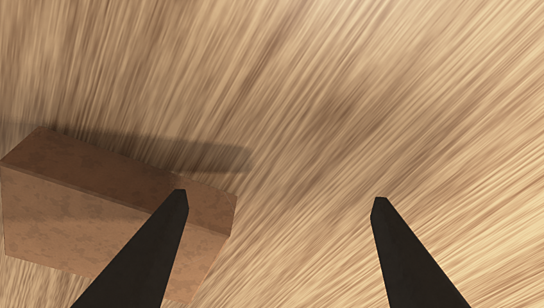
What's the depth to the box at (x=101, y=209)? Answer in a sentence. It's 4.2 inches away.
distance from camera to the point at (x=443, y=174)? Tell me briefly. Roughly 4.6 inches from the viewpoint.
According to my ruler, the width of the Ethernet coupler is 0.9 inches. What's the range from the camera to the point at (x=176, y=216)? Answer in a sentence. It's 3.6 inches away.
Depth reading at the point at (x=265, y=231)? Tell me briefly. About 5.5 inches from the camera.
